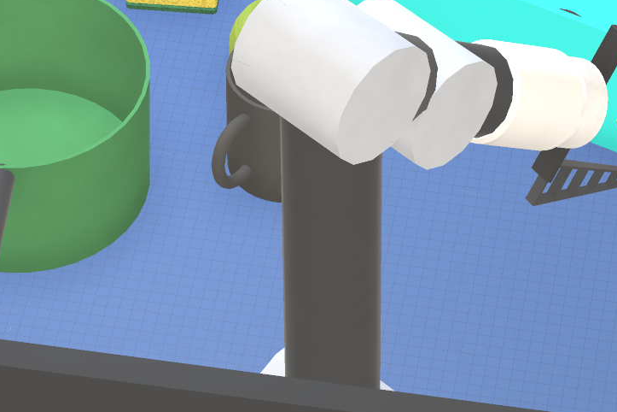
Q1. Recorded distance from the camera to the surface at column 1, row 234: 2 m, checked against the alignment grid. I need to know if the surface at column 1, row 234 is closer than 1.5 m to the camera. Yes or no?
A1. No.

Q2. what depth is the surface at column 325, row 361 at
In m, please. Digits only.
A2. 1.8

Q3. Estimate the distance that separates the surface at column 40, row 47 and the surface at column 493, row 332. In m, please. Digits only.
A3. 0.32

